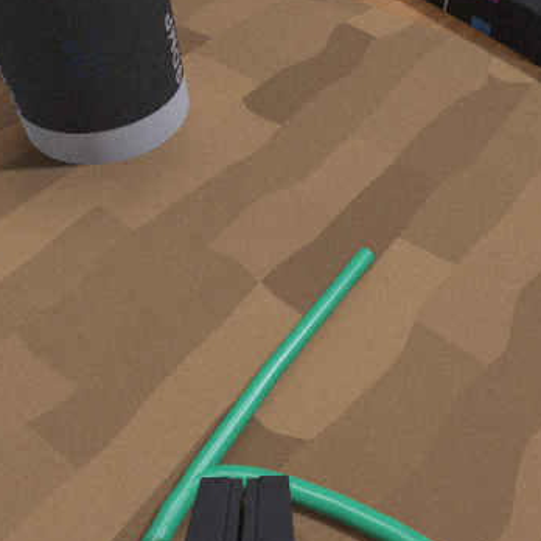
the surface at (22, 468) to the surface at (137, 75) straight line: 132 millimetres
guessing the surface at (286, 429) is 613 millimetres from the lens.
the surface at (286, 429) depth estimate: 161 millimetres
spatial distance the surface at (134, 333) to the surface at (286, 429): 56 millimetres
